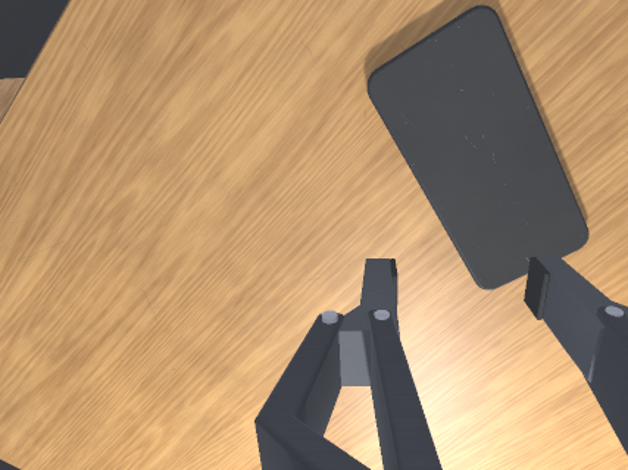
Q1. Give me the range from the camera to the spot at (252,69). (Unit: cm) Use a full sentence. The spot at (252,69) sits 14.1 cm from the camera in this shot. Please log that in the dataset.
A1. The depth of the spot at (252,69) is 14.1 cm.

